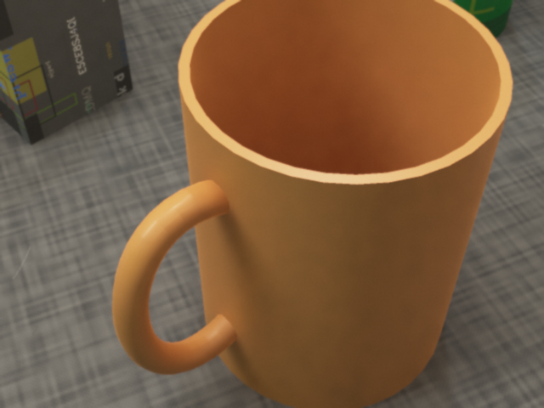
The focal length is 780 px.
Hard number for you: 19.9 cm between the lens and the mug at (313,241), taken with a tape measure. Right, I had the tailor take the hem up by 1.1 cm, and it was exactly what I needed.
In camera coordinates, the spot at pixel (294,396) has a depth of 26.2 cm.
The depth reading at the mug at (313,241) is 19.9 cm.
